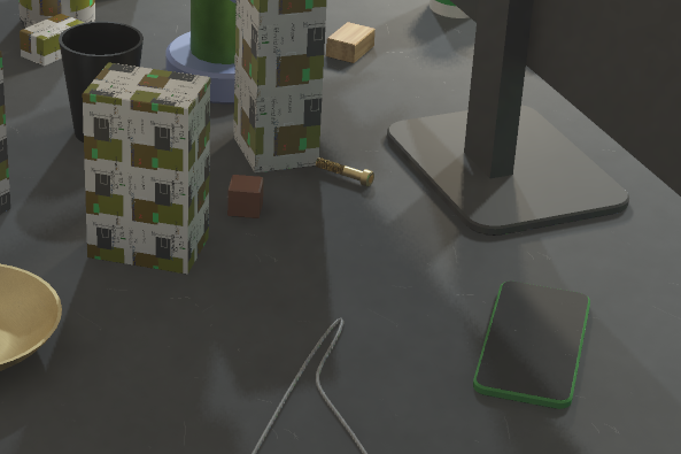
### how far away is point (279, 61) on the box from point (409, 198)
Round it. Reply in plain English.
The segment joining point (279, 61) on the box and point (409, 198) has a length of 0.2m.

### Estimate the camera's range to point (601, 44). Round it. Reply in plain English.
The z-distance from the camera to point (601, 44) is 1.3m.

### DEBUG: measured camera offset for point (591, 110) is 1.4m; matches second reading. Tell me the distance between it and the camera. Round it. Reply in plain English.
The z-distance from the camera to point (591, 110) is 1.4m.

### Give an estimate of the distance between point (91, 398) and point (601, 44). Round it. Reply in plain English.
Taking depth into account, point (91, 398) and point (601, 44) are 0.5m apart.

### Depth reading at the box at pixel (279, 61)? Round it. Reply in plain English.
The box at pixel (279, 61) sits 1.5m from the camera.

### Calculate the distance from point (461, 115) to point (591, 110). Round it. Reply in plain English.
The direct distance between point (461, 115) and point (591, 110) works out to 0.3m.

